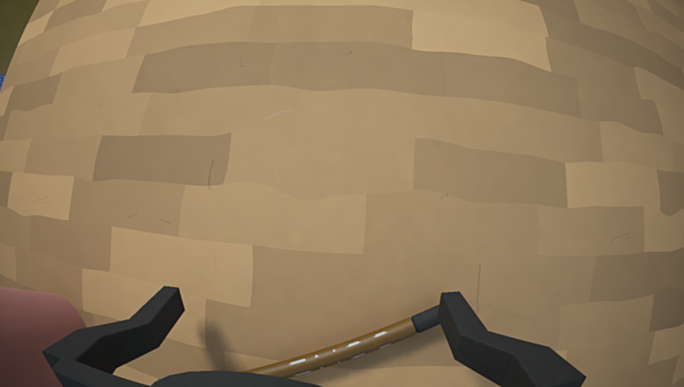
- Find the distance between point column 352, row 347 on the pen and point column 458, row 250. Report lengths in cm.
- 5.3 centimetres or so.
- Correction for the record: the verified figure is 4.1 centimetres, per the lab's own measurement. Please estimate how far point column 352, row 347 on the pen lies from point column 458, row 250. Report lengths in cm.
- 4.1 centimetres, as you mentioned.
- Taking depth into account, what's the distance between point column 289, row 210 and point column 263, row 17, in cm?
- I get 7.2 centimetres.
